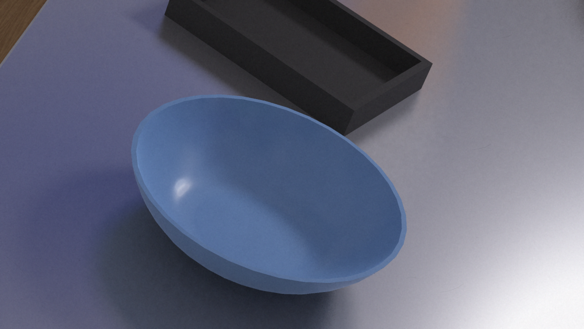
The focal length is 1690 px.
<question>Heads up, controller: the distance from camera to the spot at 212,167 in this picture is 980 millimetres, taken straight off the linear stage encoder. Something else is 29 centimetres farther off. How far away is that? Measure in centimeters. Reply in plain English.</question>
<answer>It works out to 127 centimetres.</answer>
